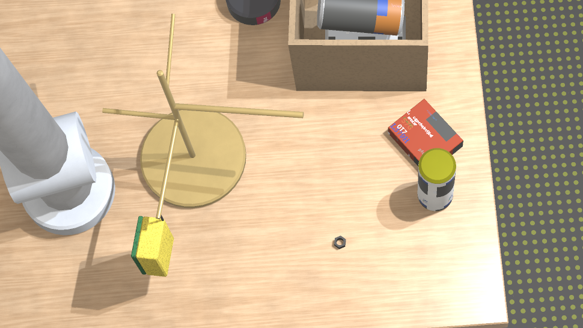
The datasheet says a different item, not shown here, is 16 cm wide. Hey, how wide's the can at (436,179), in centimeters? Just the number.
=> 5
